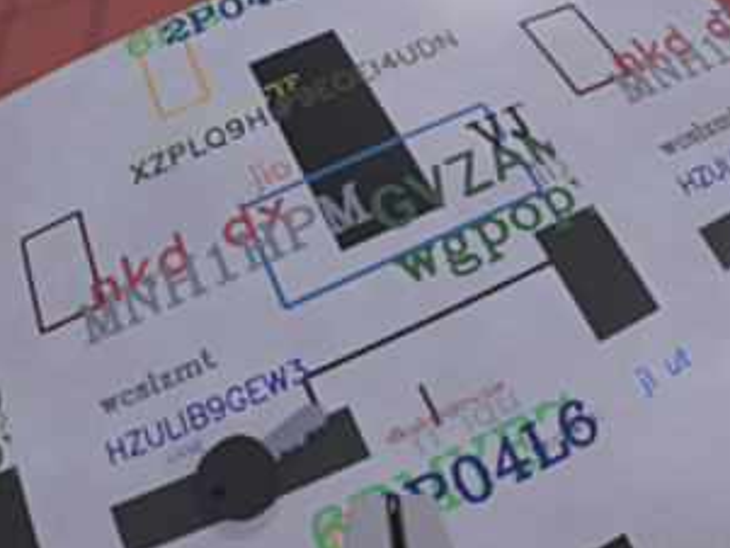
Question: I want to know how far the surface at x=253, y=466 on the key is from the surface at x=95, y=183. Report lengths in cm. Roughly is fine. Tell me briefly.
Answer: Roughly 12 centimeters.

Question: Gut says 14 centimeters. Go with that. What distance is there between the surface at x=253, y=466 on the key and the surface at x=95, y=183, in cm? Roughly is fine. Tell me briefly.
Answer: Looks like 12 centimeters.

